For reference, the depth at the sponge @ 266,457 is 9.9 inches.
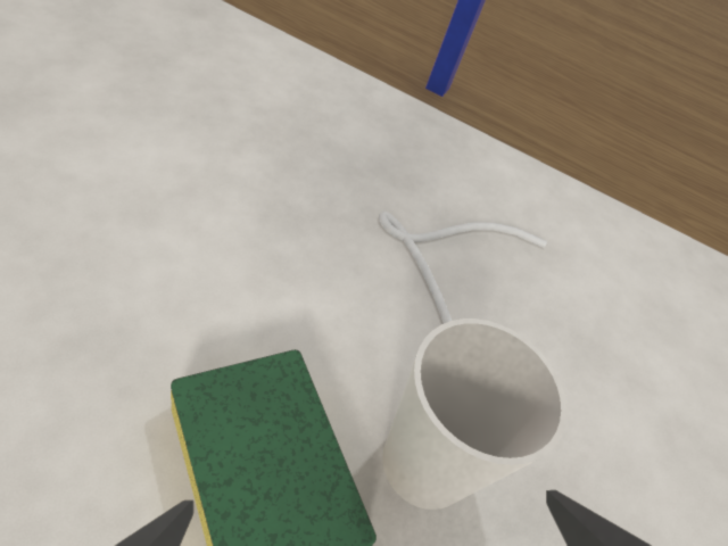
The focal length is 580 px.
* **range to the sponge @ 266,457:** 9.9 inches.
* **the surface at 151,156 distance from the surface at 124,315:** 5 inches.
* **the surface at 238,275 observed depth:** 13.5 inches.
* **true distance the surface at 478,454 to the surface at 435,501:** 2.6 inches.
